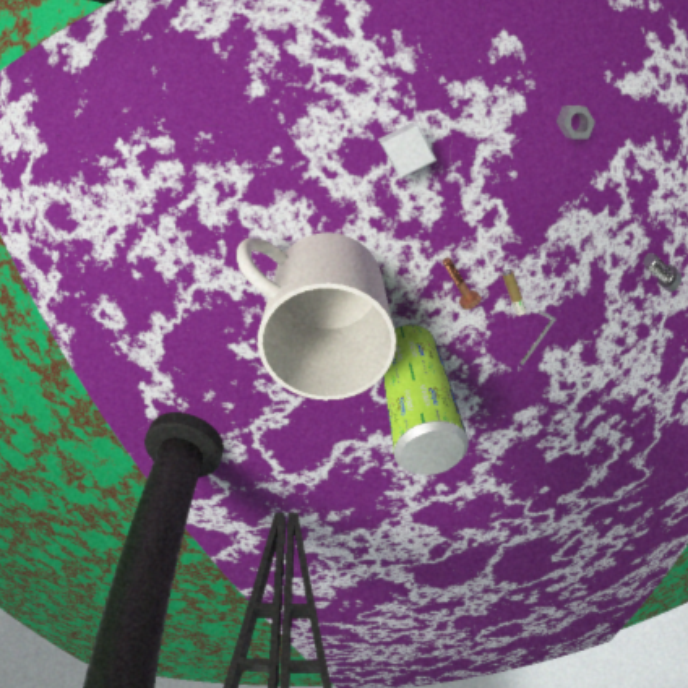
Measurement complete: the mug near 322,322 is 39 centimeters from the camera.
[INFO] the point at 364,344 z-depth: 35 centimeters
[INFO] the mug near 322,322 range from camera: 39 centimeters
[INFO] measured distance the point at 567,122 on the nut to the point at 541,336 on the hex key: 20 centimeters
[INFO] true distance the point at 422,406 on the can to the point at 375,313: 10 centimeters
